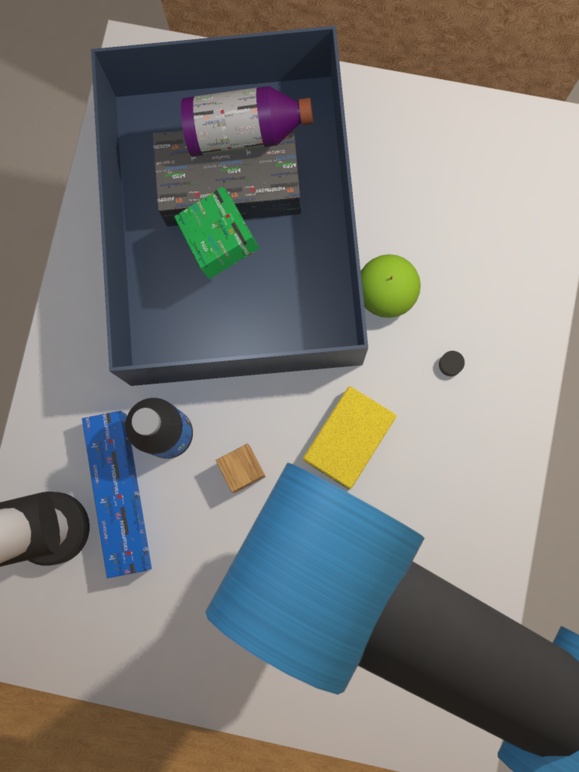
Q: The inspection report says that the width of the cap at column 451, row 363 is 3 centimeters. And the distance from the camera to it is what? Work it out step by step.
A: Actual size ≈ 3.0 cm, as given
Opposite edges: (442, 356), (460, 370)
Size in the image = sqrt((460 - 442)^2 + (370 - 356)^2) = 23 px
Focal length ≈ 870 px
Distance = focal length * actual size / size in the image = 870 * 3.0 / 23 = 113.5 cm
